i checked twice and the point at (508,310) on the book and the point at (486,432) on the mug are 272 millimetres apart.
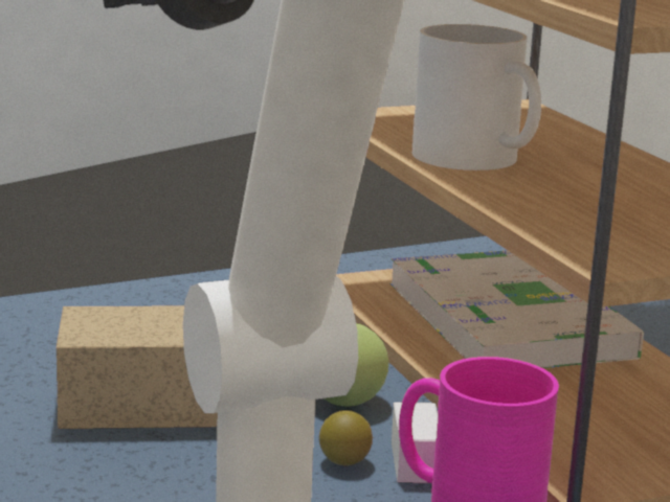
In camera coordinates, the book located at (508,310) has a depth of 958 millimetres.
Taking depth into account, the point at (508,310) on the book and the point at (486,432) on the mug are 272 millimetres apart.
